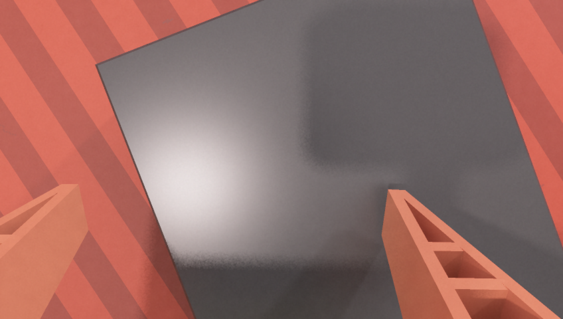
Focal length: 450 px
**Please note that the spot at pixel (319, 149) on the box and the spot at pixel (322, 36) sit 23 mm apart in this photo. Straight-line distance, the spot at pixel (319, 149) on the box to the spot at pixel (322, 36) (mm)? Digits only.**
23

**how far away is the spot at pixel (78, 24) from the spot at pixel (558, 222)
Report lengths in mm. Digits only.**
146

